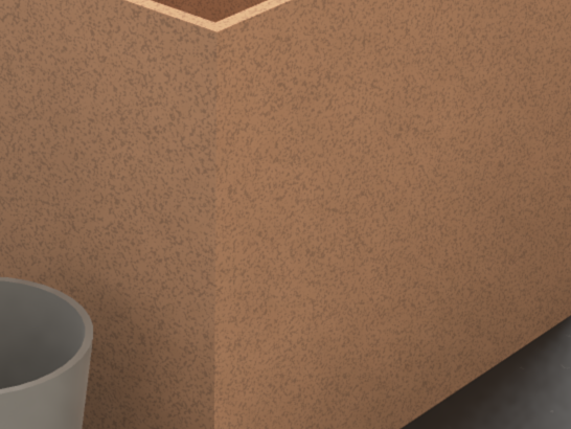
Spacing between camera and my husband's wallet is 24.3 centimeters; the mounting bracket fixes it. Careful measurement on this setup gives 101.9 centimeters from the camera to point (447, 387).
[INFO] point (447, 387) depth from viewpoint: 101.9 centimeters
